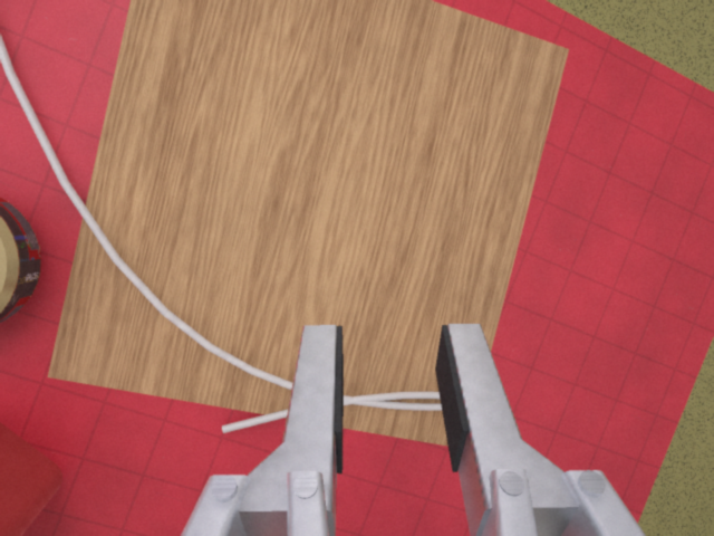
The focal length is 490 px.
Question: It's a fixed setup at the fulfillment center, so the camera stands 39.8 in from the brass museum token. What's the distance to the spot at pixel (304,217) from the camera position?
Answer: 12.7 in.

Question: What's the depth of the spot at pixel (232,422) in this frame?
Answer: 12.9 in.

